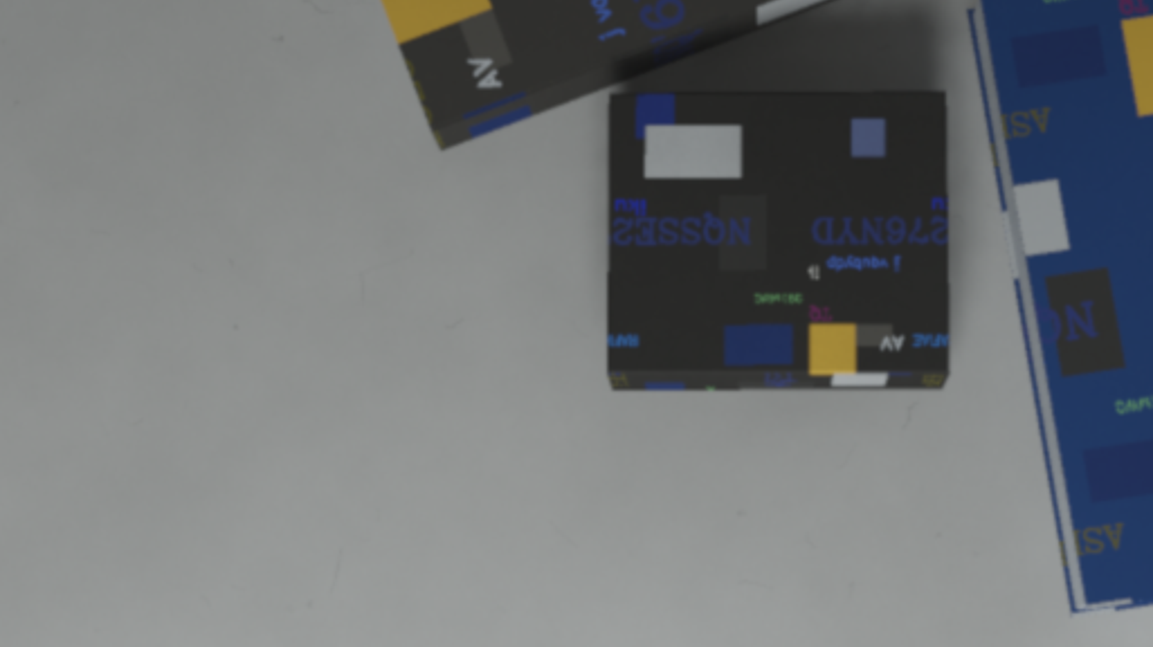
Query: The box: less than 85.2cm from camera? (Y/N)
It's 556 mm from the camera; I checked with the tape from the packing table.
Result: Y
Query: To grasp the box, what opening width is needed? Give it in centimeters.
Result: 7.3cm
